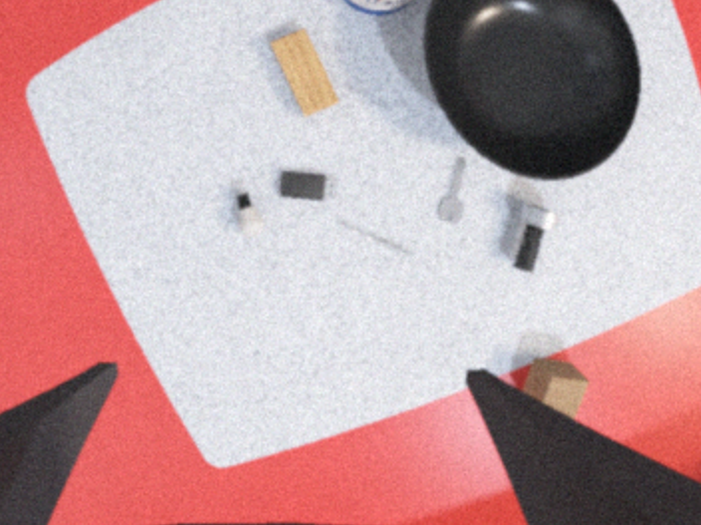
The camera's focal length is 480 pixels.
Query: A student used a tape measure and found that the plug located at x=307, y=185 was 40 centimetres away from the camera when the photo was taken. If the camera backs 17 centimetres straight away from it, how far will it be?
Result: It works out to 57 centimetres.
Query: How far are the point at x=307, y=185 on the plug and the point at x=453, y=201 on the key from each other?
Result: 12.7 centimetres
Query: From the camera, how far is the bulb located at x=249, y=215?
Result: The camera is 39.2 centimetres from the bulb located at x=249, y=215.
